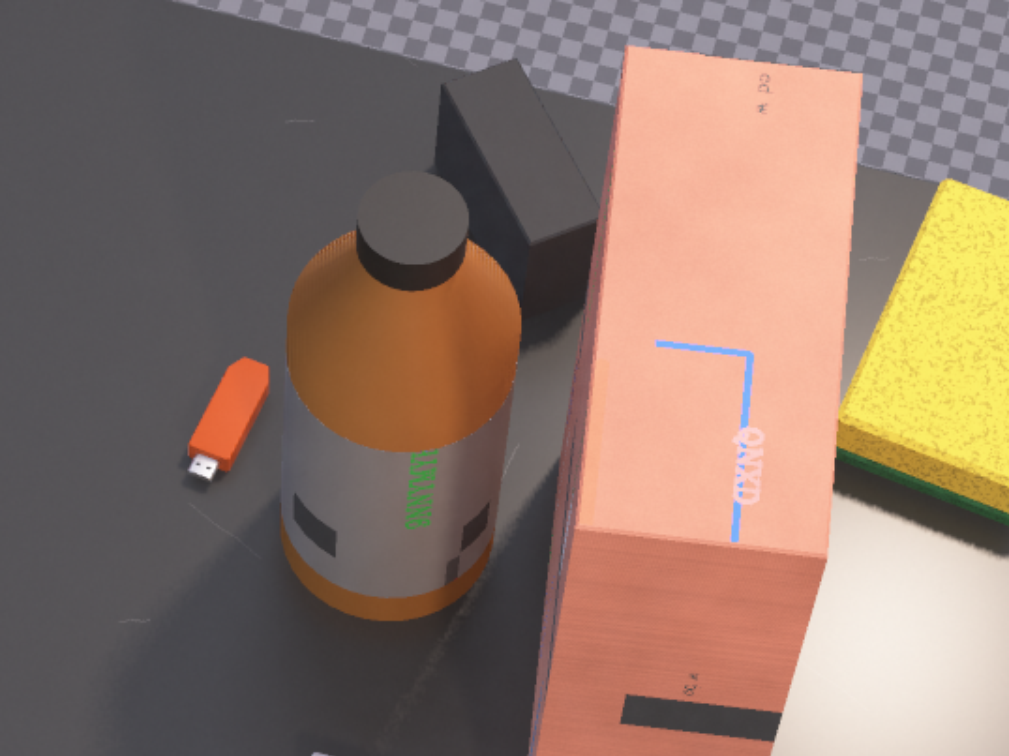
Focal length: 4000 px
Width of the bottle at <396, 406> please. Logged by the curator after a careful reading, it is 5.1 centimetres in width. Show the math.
Real span: about 5.1 cm (your figure)
No estimate is needed, so the answer is 5.1 cm.
